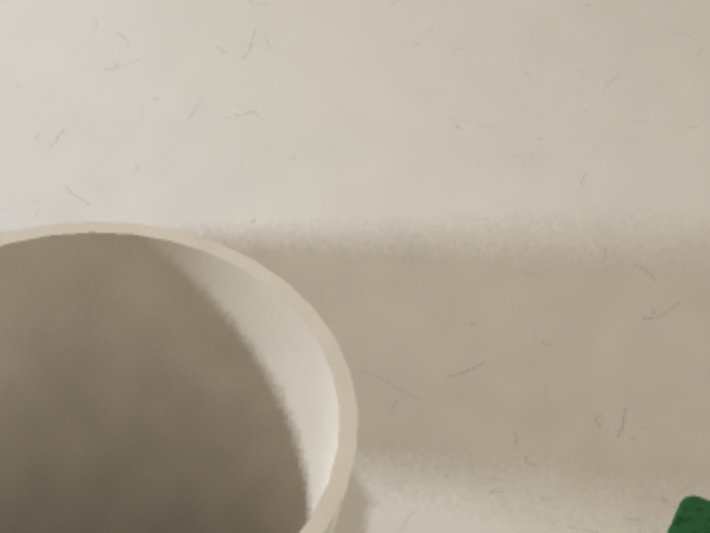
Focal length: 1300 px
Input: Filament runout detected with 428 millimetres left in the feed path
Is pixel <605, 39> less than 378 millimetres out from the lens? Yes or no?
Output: no
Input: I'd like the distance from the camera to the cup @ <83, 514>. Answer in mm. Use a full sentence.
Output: The distance from the camera to the cup @ <83, 514> is 277 millimetres.
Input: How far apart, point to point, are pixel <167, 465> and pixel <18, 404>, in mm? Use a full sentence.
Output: Measured in 3D, the distance from pixel <167, 465> to pixel <18, 404> is 35 millimetres.
